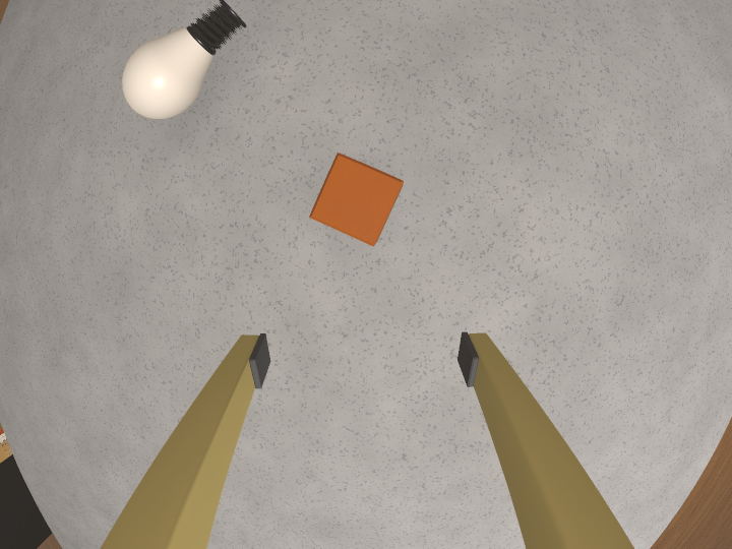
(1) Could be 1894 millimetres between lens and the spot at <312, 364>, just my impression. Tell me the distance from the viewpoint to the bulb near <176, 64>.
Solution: 144 millimetres
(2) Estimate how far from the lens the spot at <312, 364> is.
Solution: 209 millimetres
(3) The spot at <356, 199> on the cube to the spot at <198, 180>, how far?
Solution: 109 millimetres
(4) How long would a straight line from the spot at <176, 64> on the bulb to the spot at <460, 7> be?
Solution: 165 millimetres
